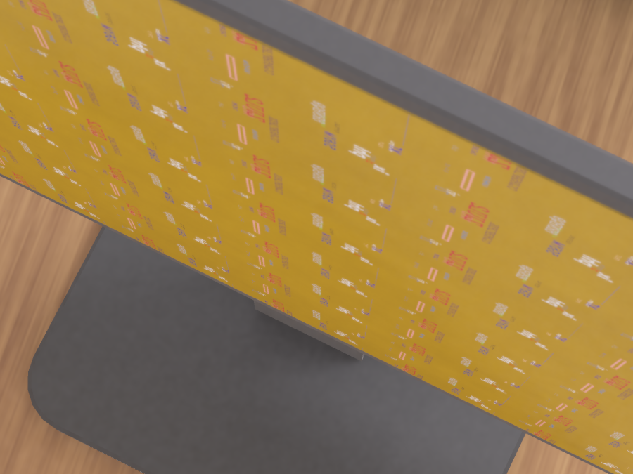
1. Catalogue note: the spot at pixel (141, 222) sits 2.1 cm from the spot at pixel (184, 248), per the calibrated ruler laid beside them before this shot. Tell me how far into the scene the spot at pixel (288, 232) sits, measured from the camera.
54.7 cm
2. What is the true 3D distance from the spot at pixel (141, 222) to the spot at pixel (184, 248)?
2.1 cm
